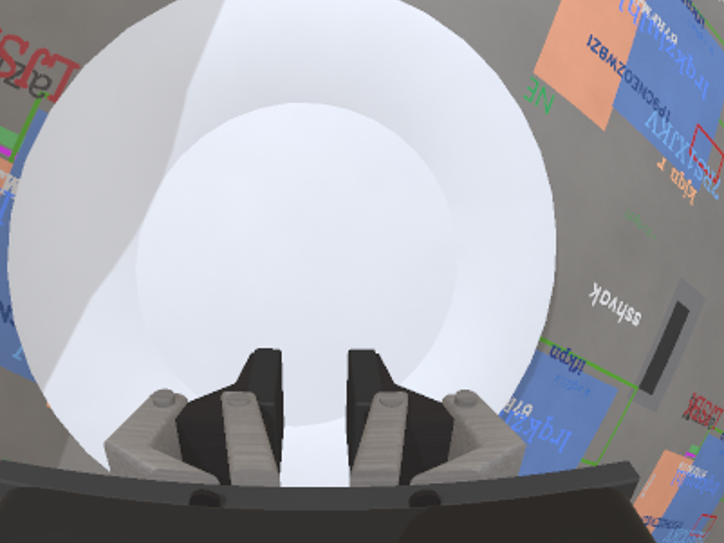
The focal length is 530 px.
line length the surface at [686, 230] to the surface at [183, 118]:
0.335 m
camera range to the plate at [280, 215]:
0.232 m
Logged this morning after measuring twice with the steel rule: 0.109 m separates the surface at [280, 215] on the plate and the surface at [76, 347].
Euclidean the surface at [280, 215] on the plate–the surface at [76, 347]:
0.109 m
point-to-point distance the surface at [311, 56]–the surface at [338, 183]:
0.059 m
